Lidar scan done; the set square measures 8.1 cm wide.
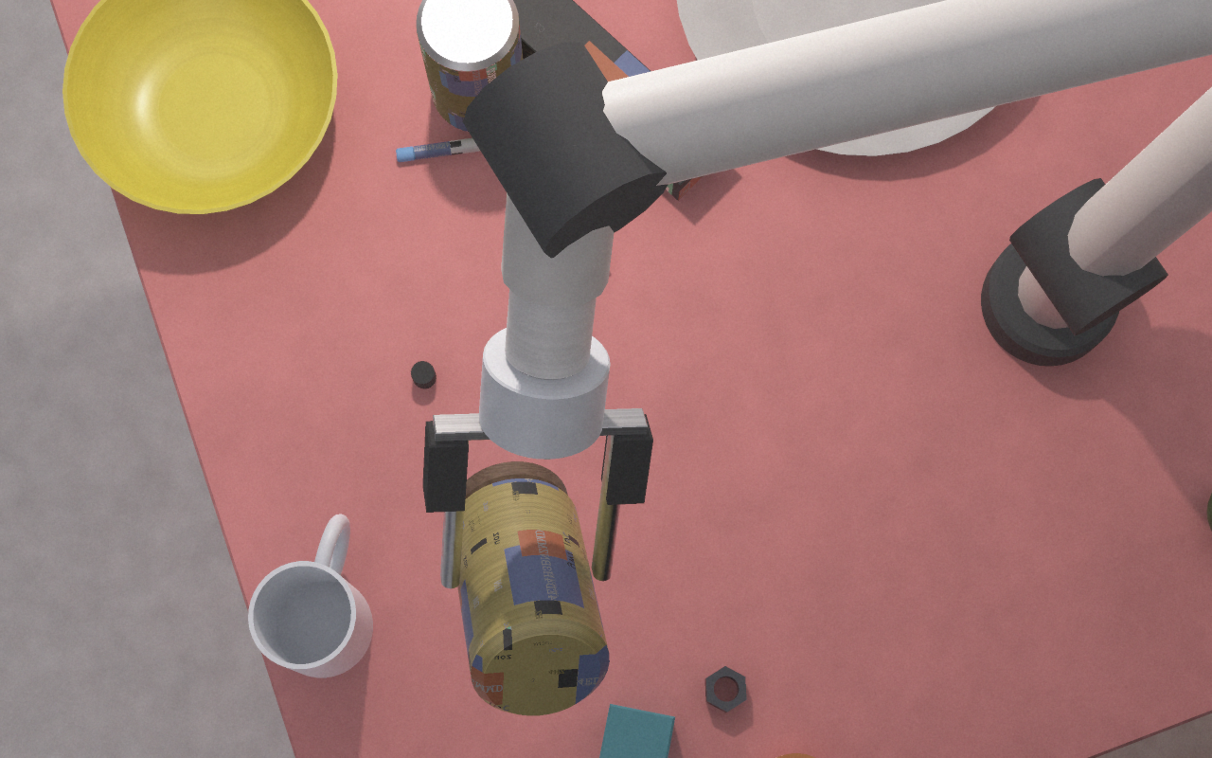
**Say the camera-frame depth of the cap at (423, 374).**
The cap at (423, 374) sits about 124.5 cm away.

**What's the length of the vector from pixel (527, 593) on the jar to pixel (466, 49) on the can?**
Roughly 38.8 cm in a straight line.

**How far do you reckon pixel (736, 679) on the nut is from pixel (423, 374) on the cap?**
I get 28.9 cm.

